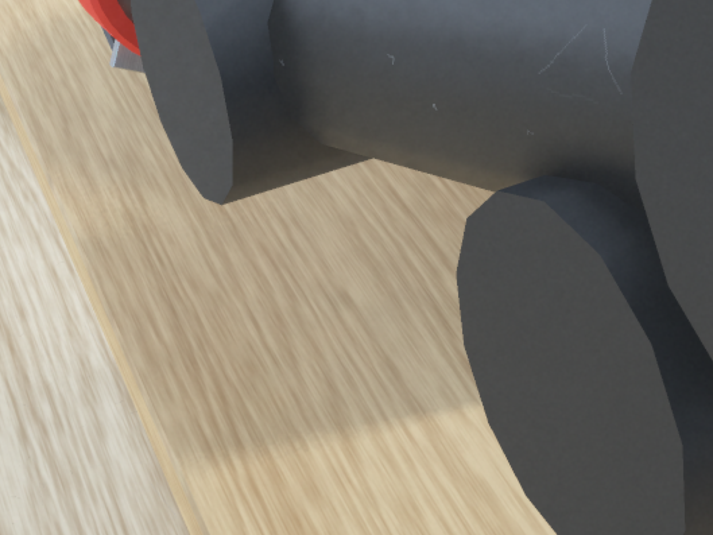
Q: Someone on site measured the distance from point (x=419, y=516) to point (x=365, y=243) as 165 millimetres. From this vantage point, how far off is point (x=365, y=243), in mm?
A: 641mm
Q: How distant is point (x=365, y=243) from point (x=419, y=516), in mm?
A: 165mm
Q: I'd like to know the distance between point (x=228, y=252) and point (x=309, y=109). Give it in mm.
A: 276mm
